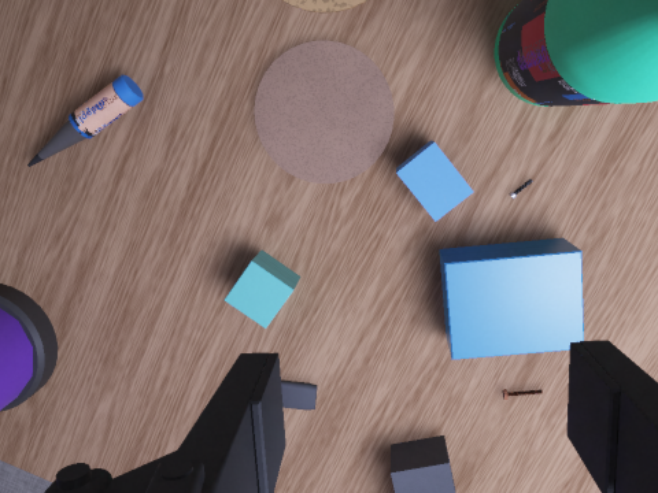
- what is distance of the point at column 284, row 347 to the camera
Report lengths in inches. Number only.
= 16.7
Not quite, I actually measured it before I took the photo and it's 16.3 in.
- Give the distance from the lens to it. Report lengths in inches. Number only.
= 16.3
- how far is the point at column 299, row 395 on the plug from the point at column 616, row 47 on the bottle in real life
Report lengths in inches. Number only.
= 11.6
